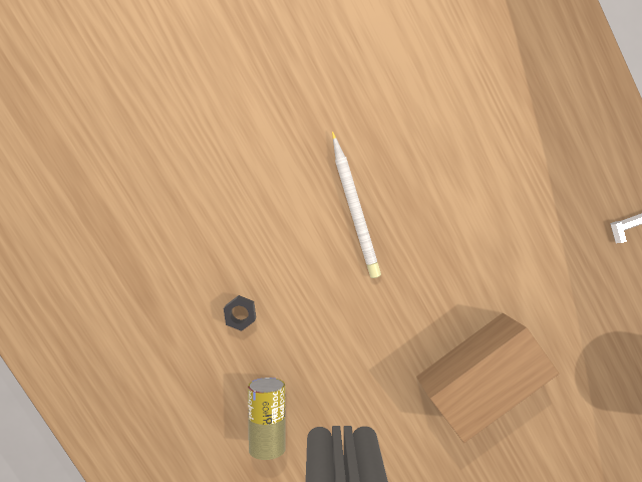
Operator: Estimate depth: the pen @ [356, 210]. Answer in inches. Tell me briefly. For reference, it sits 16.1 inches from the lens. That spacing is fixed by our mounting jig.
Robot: The depth at the pen @ [356, 210] is 16.1 inches.
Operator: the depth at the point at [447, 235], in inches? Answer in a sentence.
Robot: The z-distance from the camera to the point at [447, 235] is 16.8 inches.
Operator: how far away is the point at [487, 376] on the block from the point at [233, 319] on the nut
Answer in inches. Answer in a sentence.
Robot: Measured in 3D, the distance from the point at [233, 319] on the nut to the point at [487, 376] on the block is 8.8 inches.
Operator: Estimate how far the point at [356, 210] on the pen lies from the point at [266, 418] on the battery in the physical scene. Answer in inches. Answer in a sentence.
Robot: A straight line from the point at [266, 418] on the battery to the point at [356, 210] on the pen would be 7.7 inches long.
